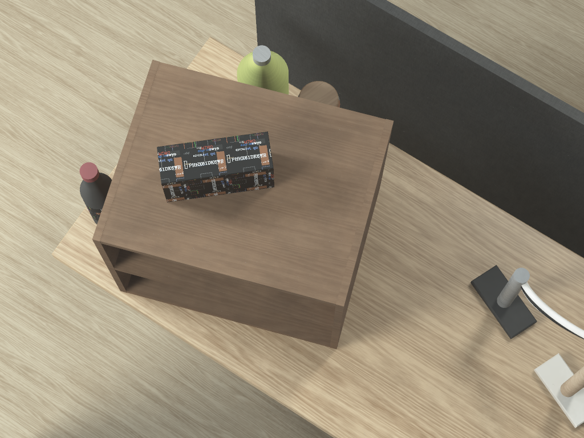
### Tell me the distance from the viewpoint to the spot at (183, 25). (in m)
approximately 3.09 metres

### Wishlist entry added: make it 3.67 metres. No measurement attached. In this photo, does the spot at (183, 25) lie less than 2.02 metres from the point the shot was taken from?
no

